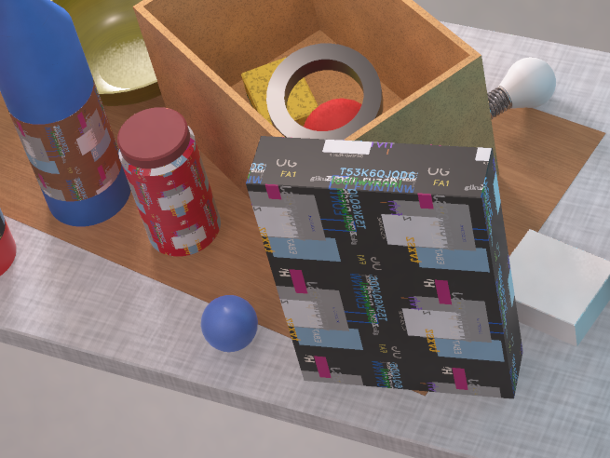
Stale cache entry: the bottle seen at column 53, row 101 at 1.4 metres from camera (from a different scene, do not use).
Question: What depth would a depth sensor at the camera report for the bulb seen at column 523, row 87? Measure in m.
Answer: About 1.99 metres

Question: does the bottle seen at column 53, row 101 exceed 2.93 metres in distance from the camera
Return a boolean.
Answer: False

